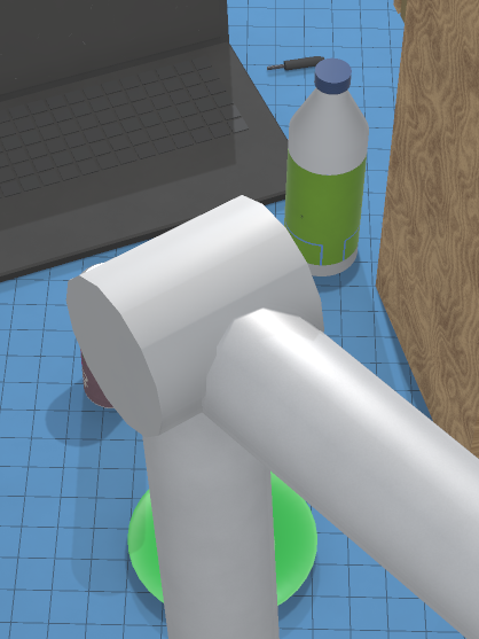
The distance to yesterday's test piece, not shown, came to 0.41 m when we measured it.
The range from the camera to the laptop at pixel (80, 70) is 1.72 m.
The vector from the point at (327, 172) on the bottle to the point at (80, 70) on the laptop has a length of 0.35 m.
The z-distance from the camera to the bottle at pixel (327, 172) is 1.48 m.
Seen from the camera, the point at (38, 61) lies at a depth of 1.69 m.
